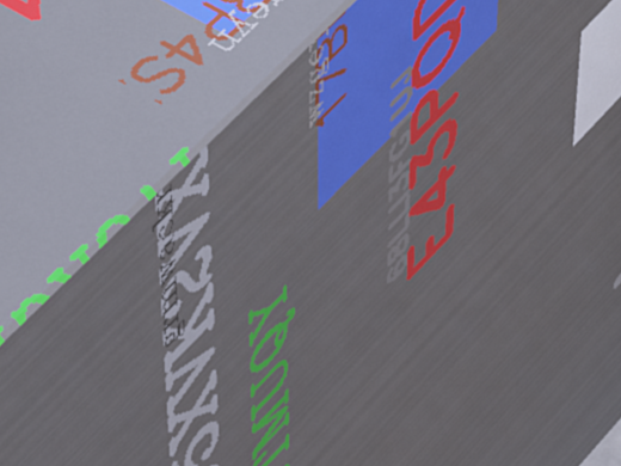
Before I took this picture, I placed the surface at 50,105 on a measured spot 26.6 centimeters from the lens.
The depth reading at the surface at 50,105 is 26.6 centimeters.
